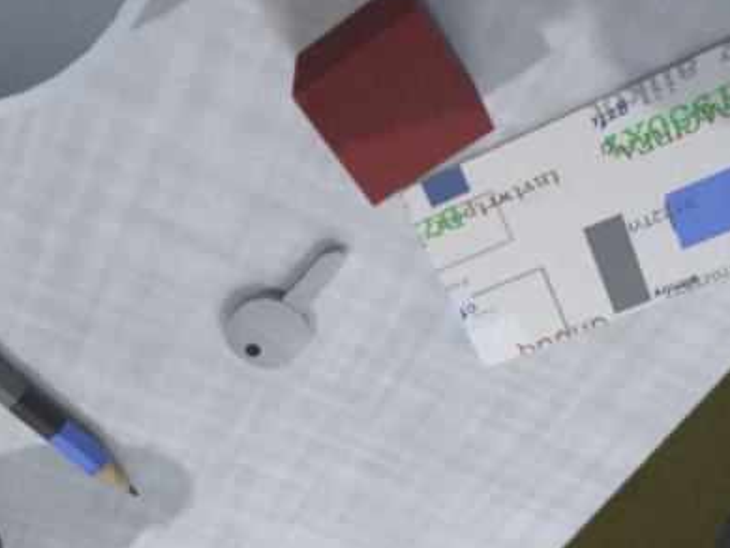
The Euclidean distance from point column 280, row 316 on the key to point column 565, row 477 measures 9.5 cm.
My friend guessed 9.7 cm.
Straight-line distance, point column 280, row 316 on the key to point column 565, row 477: 9.5 cm.
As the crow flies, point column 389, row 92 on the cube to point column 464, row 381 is 9.1 cm.
